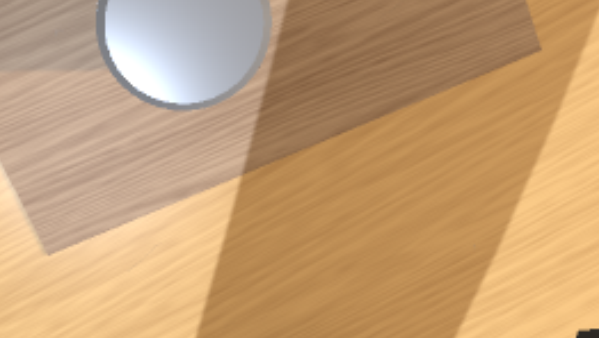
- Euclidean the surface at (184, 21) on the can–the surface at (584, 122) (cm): 27.3
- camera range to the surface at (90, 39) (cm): 41.3
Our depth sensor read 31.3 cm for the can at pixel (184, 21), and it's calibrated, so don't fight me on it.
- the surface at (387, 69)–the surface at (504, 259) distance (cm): 14.2
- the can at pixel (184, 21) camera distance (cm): 31.3
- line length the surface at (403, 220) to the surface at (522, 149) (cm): 8.1
